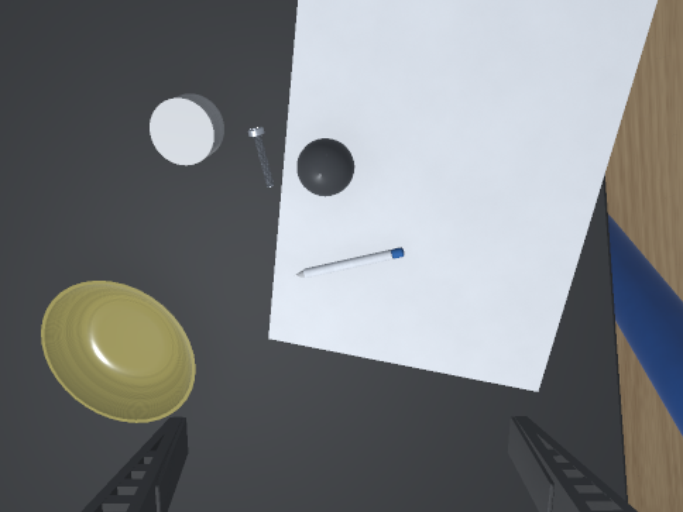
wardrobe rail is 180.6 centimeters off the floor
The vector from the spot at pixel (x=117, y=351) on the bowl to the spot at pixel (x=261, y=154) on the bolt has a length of 23.2 centimeters.
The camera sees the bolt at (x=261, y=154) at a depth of 40.8 centimeters.
